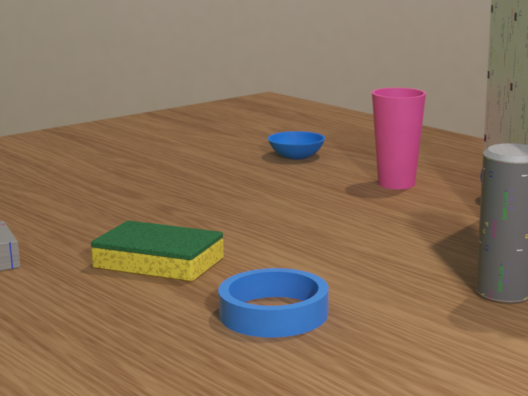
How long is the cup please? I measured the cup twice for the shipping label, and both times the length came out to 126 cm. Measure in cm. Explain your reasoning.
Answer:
126 cm can't be right, so I'll go by the picture.
Distance: about 120.8 cm
Edges: (398, 87), (398, 188)
Size in pixels = 188 - 87 = 101 px
Focal length: about 990 px
Actual size = distance * size in pixels / focal length = 120.8 * 101 / 990 = 12.3 cm
